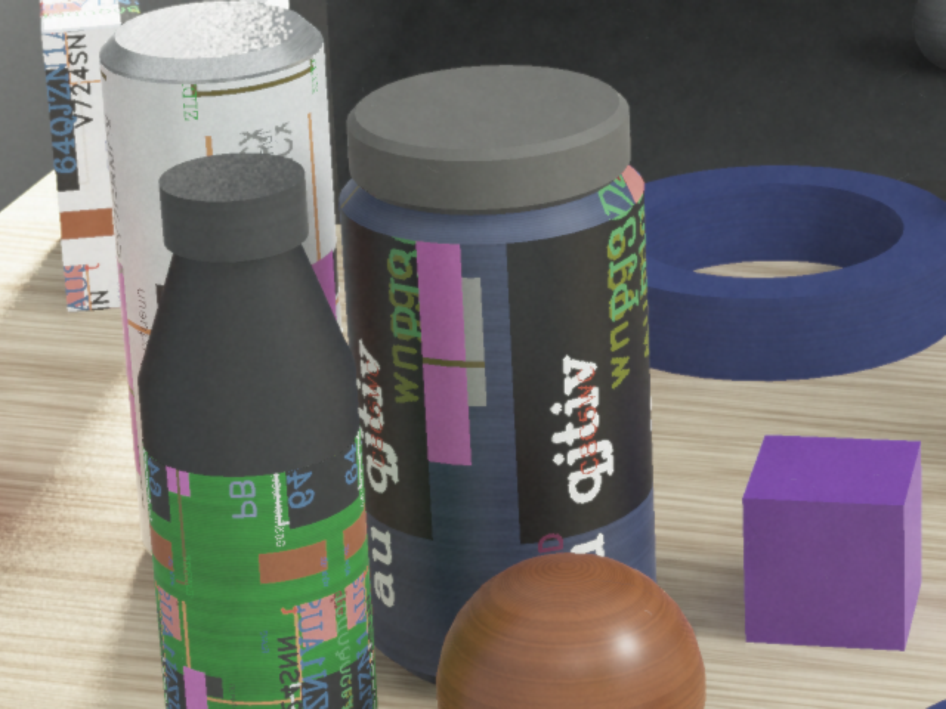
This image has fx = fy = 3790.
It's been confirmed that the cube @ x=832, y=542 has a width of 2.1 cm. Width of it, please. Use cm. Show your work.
Physical span ~ 2.1 cm (given)
There's nothing to calculate: the width is 2.1 cm.
